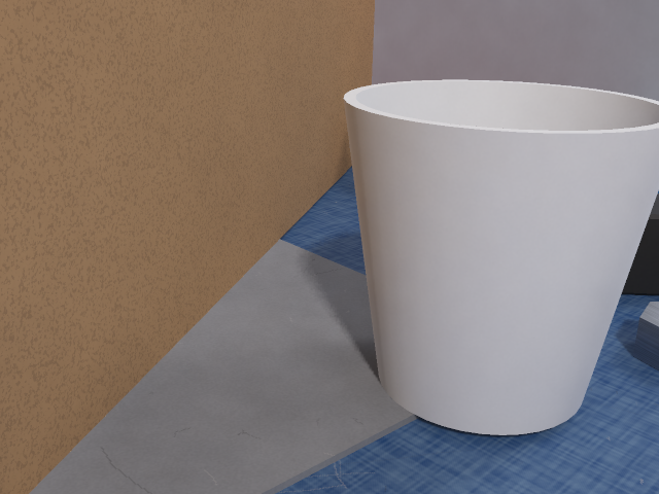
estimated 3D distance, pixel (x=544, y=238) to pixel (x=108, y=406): 117 mm
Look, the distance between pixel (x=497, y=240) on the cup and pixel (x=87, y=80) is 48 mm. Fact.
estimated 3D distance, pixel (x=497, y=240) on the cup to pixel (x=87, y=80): 48 mm
